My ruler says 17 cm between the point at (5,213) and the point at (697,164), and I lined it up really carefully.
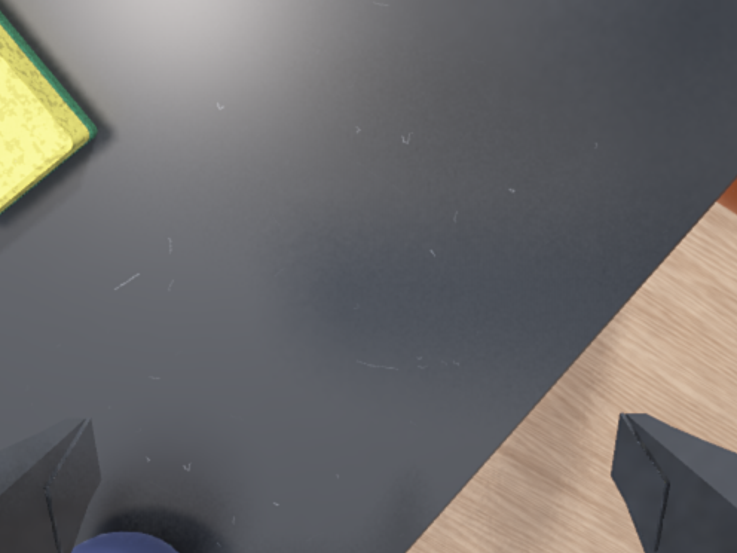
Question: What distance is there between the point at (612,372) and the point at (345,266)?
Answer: Straight-line distance, the point at (612,372) to the point at (345,266): 67.8 cm.

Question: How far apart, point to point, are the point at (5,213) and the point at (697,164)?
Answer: Going straight from the point at (5,213) to the point at (697,164) covers 17 cm.

